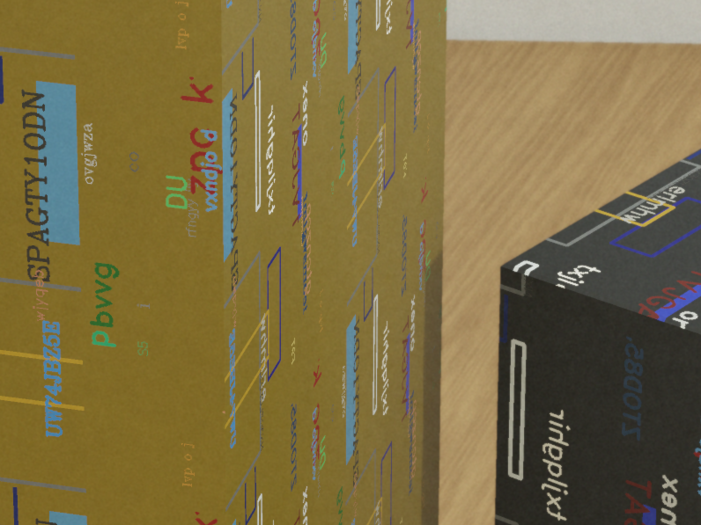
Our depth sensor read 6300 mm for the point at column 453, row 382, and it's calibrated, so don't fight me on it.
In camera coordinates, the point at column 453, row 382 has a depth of 6300 mm.
